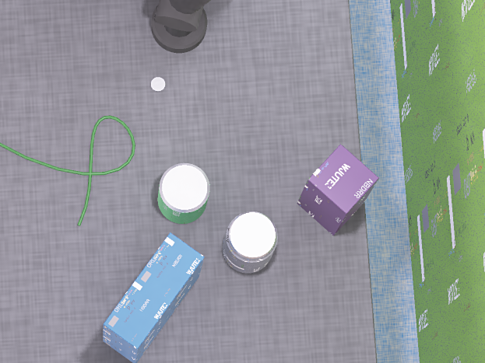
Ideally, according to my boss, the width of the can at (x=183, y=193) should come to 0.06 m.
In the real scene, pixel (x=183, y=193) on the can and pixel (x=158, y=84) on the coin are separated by 0.22 m, point to point.
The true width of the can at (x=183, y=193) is 0.07 m.
